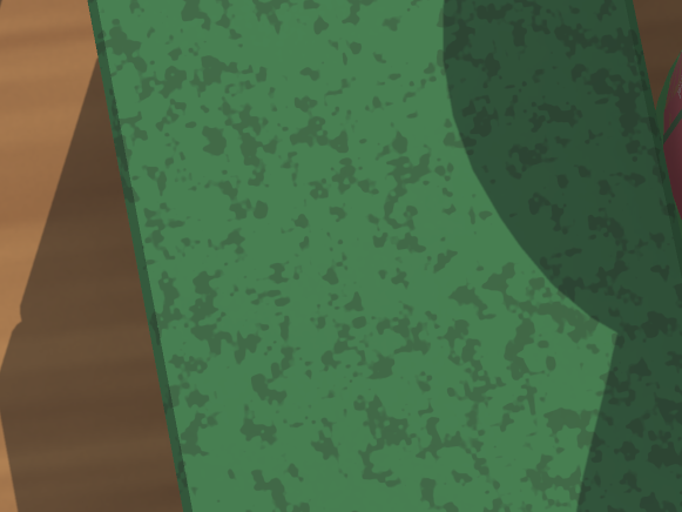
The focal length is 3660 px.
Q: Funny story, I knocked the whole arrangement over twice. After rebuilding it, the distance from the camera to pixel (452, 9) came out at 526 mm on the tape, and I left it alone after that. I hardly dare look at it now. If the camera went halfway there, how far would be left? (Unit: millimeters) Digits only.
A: 263
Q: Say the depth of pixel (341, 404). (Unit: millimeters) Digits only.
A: 519
